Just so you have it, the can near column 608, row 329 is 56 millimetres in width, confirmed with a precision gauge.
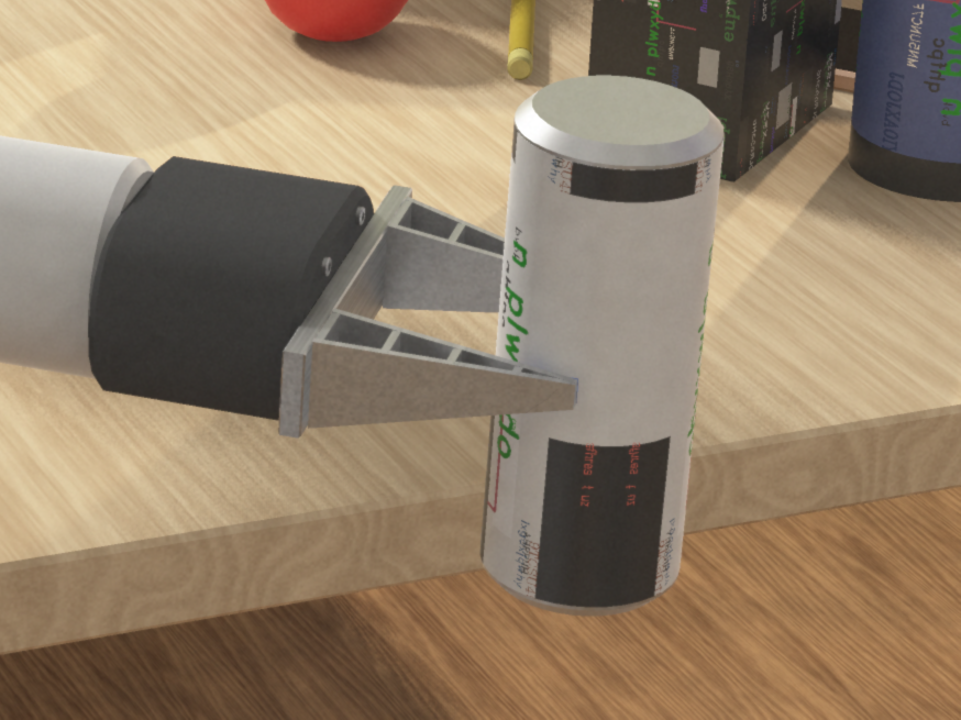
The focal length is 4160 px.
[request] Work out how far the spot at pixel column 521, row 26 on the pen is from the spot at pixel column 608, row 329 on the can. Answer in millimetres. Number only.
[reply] 607
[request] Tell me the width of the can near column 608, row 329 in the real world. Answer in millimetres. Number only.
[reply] 56
